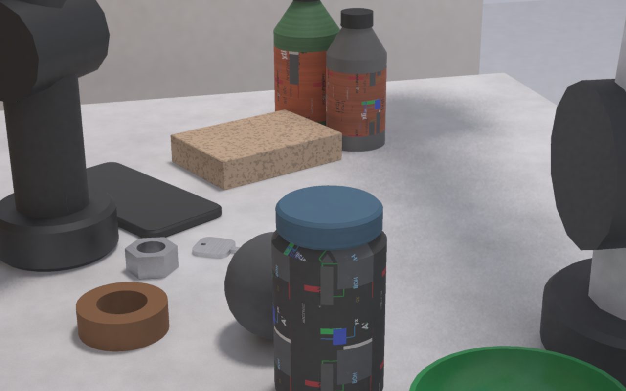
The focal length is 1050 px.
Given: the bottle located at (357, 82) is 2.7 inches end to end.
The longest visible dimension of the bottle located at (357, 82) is 2.7 inches.
